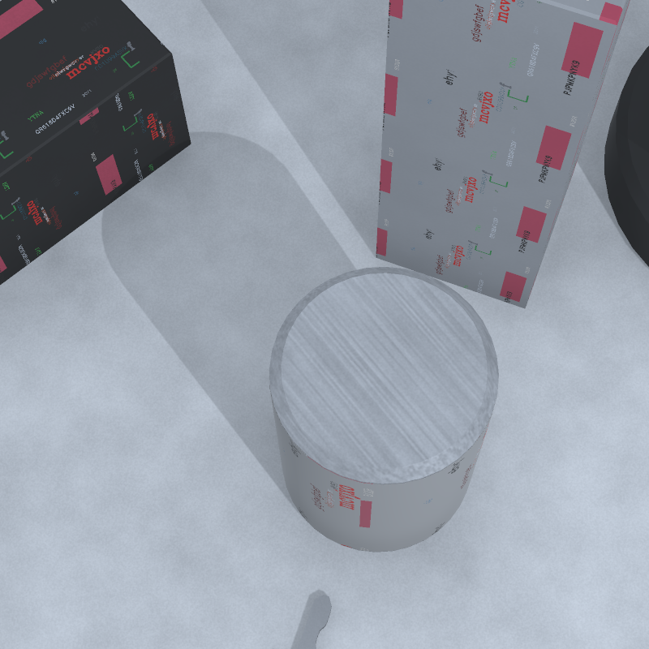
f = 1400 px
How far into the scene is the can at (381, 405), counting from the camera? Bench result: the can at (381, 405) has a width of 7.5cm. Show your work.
Actual span = 7.5 cm (as stated)
Endpoints: (269, 373), (483, 441)
Apparent span = sqrt((483 - 269)^2 + (441 - 373)^2) = 225 px
Distance = focal length * actual span / apparent span = 1400 * 7.5 / 225 = 46.7 cm
